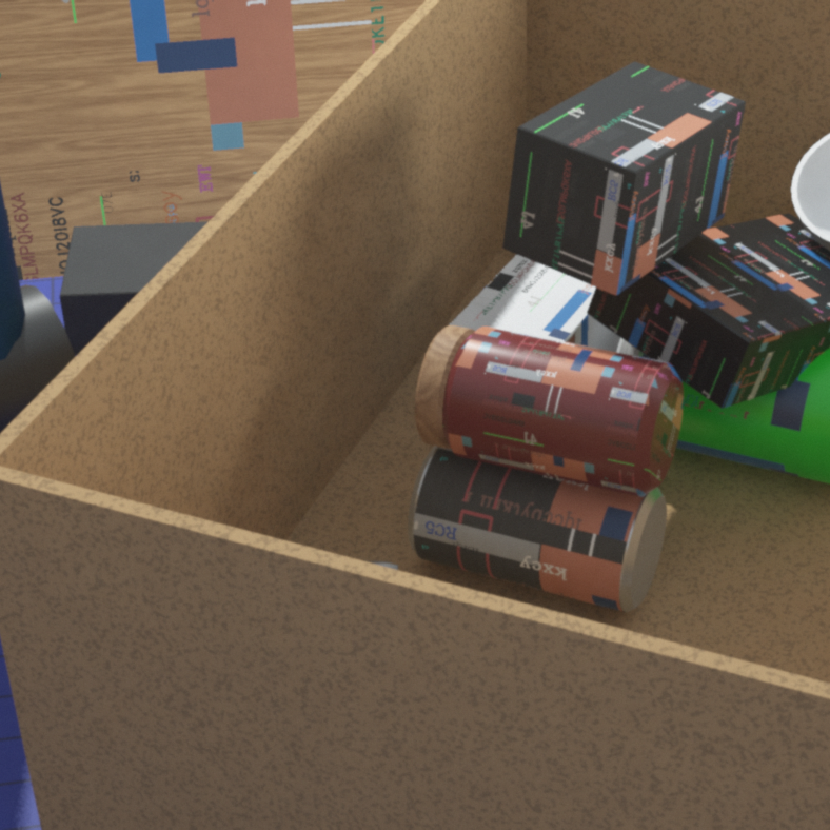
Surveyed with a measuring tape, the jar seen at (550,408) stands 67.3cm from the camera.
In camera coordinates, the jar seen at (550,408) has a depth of 67.3cm.
